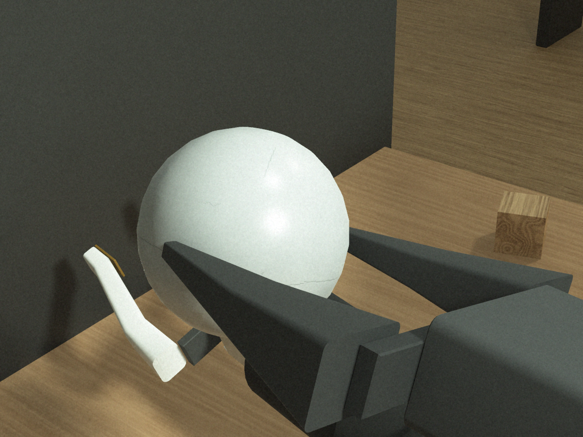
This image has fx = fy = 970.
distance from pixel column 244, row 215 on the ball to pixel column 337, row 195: 4 cm
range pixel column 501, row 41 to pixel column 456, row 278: 320 cm
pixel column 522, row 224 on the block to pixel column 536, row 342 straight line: 56 cm
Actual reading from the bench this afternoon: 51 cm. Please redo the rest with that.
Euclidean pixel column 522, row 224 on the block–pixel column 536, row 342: 51 cm
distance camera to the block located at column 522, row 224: 70 cm
